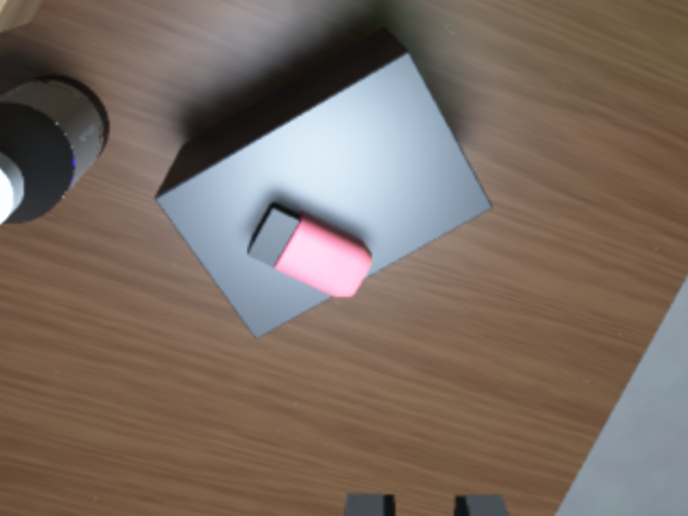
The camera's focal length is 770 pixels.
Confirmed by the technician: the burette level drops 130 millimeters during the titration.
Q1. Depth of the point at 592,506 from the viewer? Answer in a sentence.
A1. It's 1518 millimeters away.

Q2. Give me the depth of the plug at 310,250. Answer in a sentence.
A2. It's roughly 327 millimeters from the lens.

